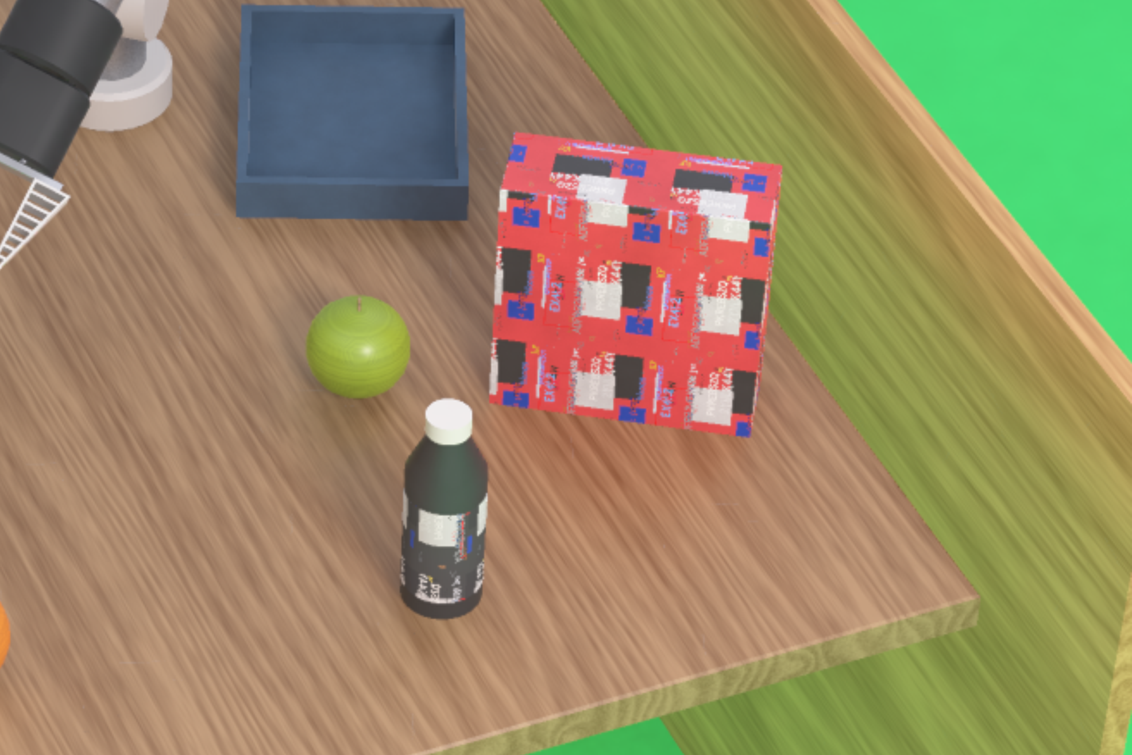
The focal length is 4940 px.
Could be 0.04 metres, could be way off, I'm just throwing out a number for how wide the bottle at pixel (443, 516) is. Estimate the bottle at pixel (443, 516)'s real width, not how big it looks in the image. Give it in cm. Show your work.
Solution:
Depth ≈ 320.0 cm
Opposite edges: (404, 506), (485, 510)
Span in pixels = √((485 - 404)² + (510 - 506)²) = 81 px
Actual span = depth × span in pixels / focal length = 320.0 × 81 / 4940 = 5.2 cm
